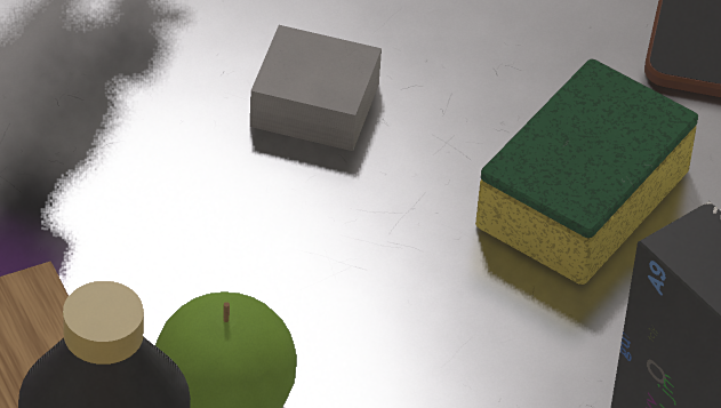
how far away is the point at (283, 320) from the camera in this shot 149 centimetres
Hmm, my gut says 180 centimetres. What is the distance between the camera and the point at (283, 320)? 149 centimetres
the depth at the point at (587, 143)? 152 centimetres
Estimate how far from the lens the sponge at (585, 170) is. 151 centimetres
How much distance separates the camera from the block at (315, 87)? 156 centimetres
